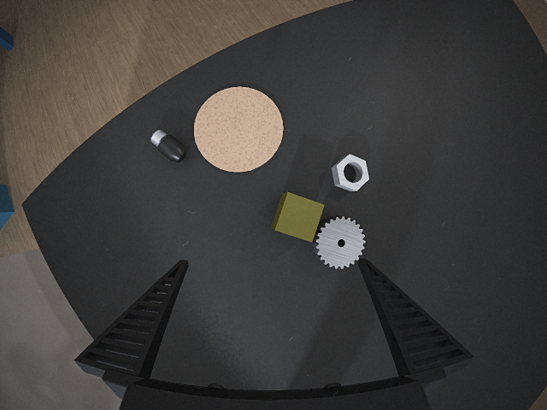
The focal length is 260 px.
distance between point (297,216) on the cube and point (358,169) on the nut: 8.6 centimeters.
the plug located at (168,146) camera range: 22.7 centimeters.
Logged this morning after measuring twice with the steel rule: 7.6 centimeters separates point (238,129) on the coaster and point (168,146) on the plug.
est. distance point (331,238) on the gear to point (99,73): 126.2 centimeters.
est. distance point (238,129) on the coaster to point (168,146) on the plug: 7.6 centimeters.
